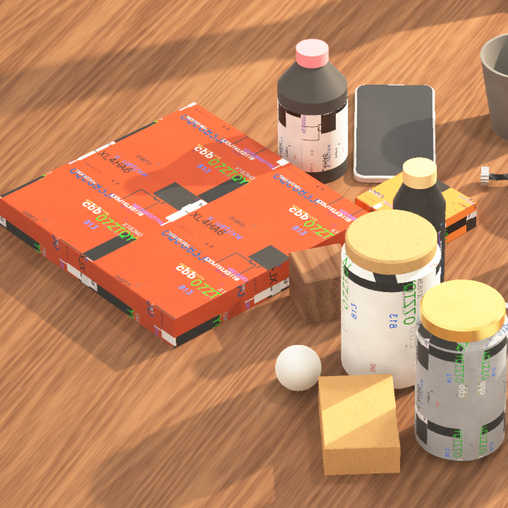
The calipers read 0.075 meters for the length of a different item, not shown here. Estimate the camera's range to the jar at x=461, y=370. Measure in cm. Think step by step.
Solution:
Real span ≈ 15.4 cm
Opposite edges: (460, 461), (462, 279)
Apparent span = √((462 − 460)² + (461 − 279)²) = 182 px
Focal length ≈ 3280 px
Depth = focal length × real span ÷ apparent span = 3280 × 15.4 ÷ 182 = 277.5 cm
